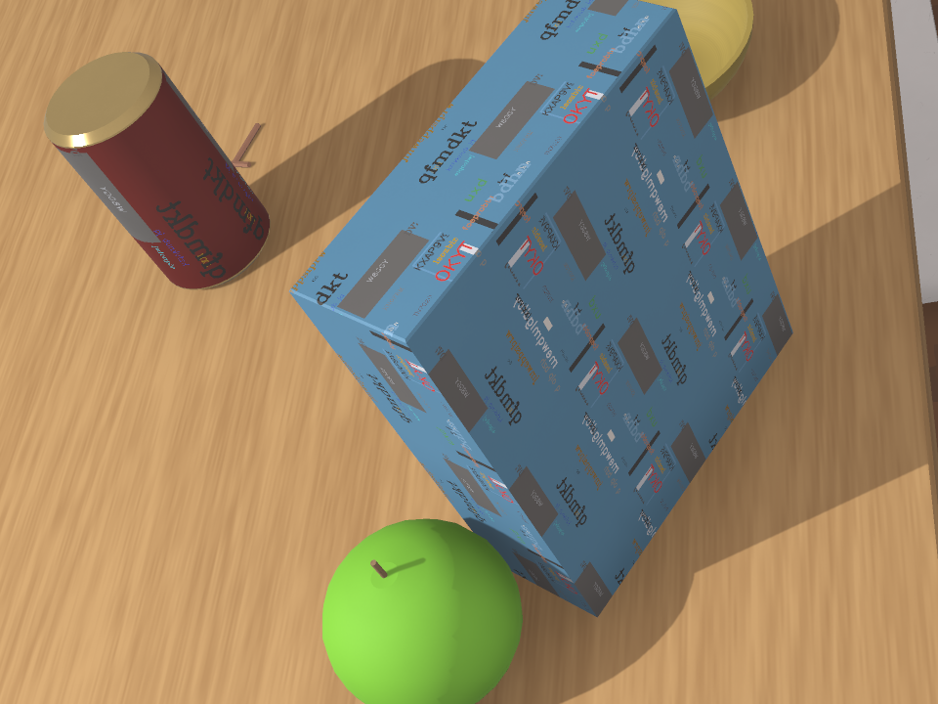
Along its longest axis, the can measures 133 mm.
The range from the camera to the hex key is 879 mm.
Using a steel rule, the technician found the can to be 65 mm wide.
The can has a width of 65 mm.
